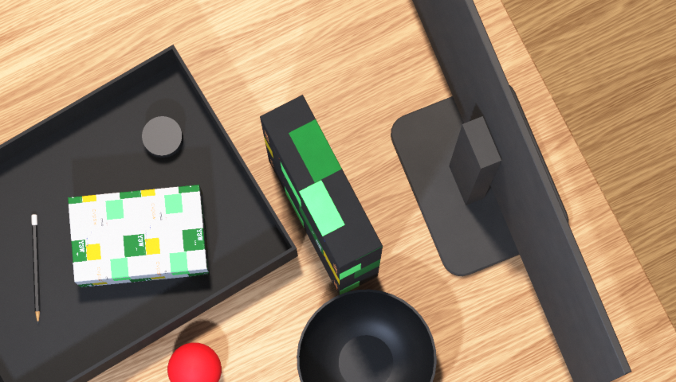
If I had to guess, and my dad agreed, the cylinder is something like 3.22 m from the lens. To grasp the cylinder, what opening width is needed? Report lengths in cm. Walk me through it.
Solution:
Depth ≈ 244.3 cm
Edge pixels: (145, 146), (180, 129)
Size in pixels = √((180 − 145)² + (146 − 129)²) = 39 px
Focal length ≈ 1940 px
True size = depth × size in pixels / focal length = 244.3 × 39 / 1940 = 4.9 cm
